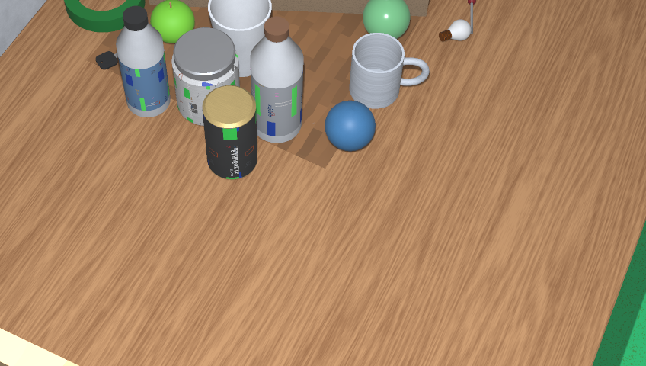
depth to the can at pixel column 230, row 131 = 1.37 m
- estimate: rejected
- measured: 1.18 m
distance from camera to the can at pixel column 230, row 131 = 1.18 m
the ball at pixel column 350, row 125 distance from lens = 1.24 m
